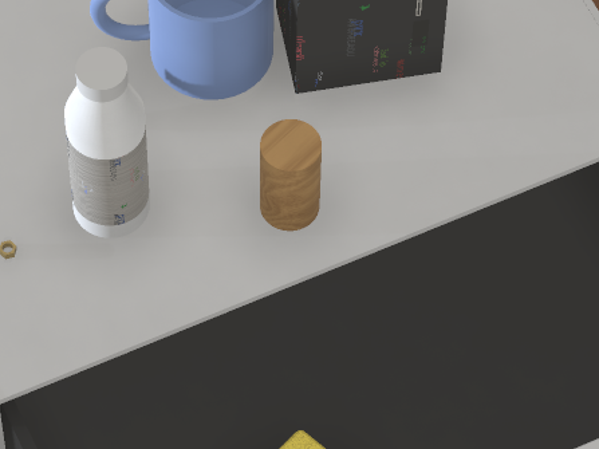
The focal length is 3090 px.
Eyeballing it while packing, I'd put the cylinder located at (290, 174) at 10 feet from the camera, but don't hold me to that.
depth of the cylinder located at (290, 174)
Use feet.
6.1
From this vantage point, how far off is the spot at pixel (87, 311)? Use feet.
6.2
